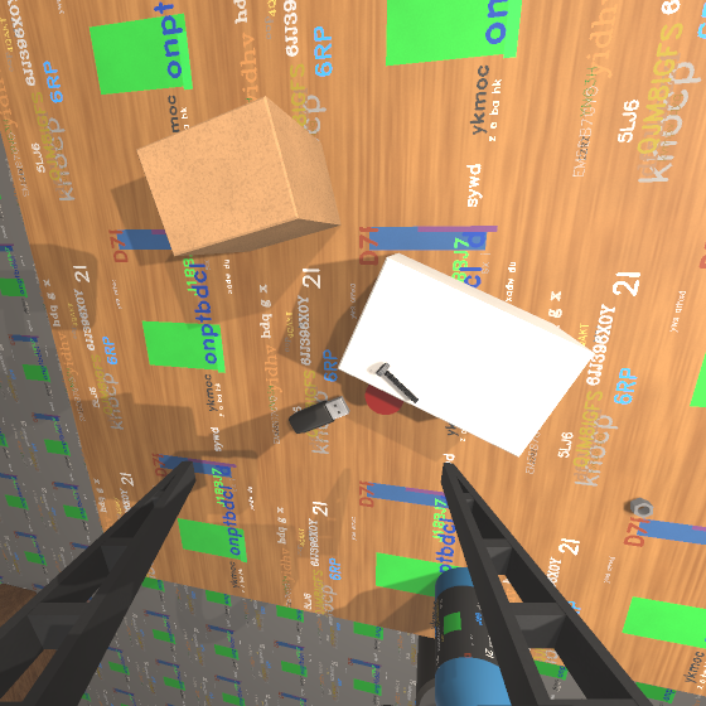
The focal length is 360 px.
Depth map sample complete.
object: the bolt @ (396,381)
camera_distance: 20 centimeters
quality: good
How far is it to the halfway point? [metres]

0.1 m

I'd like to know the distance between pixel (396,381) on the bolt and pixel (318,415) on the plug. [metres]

~0.11 m

